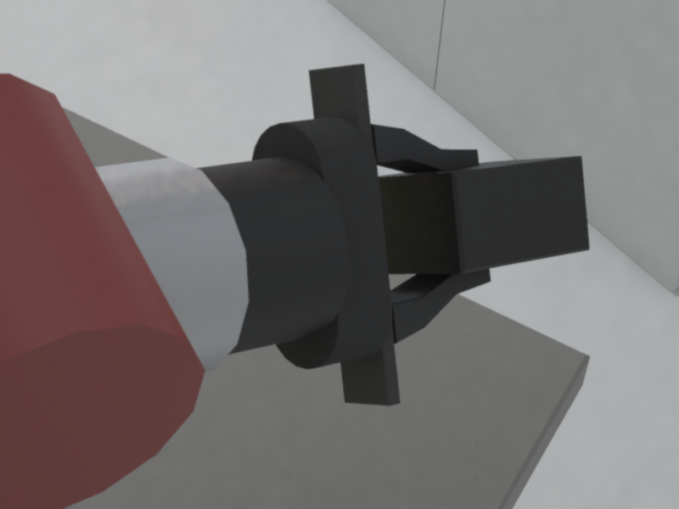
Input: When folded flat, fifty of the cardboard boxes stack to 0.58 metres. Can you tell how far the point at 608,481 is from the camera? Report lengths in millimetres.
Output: 1845 mm
